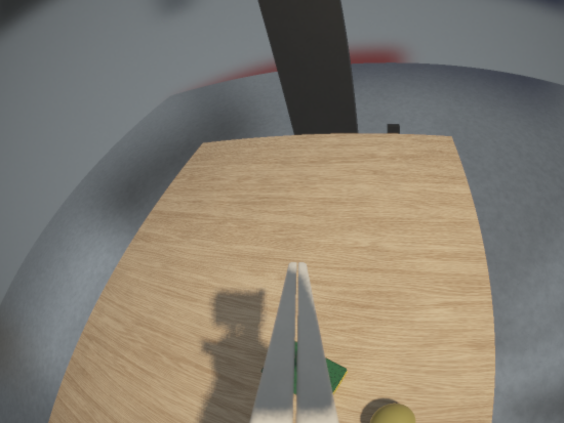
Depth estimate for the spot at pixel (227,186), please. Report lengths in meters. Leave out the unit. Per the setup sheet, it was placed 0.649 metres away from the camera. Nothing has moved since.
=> 0.649
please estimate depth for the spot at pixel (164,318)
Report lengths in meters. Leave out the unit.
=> 0.43
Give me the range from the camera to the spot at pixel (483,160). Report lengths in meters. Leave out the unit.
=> 1.668
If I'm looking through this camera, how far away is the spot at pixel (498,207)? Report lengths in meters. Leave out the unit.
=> 1.351
